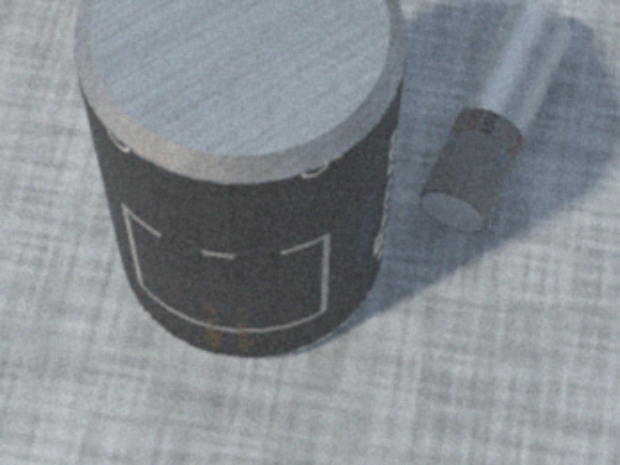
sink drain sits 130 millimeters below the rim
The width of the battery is 20 millimeters.
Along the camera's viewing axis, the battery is 433 millimeters out.
